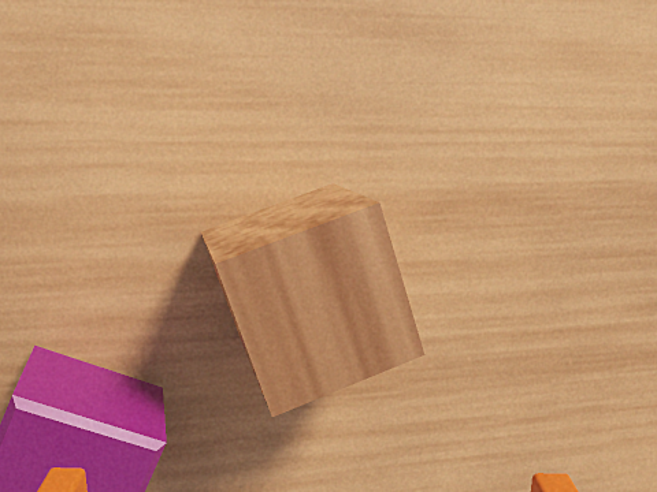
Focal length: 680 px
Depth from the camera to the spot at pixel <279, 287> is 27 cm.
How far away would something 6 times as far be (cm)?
That would be 162 cm.

